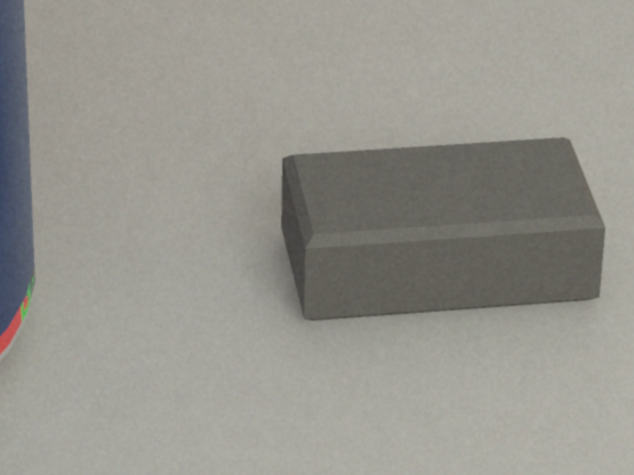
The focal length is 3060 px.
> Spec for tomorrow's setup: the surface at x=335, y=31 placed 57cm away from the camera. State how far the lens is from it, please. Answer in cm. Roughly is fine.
42cm
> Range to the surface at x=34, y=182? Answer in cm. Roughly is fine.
39cm
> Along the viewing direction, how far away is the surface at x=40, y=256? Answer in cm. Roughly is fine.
37cm
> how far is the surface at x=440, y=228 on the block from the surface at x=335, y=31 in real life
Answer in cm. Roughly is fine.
7cm
